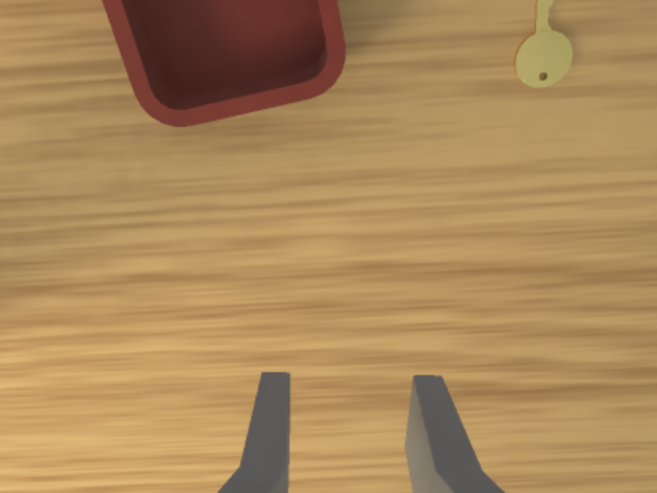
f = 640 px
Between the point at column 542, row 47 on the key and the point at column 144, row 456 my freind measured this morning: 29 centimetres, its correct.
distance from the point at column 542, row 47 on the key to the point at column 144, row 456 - 29 centimetres
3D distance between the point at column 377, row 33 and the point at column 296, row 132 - 5 centimetres
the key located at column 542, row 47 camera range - 26 centimetres
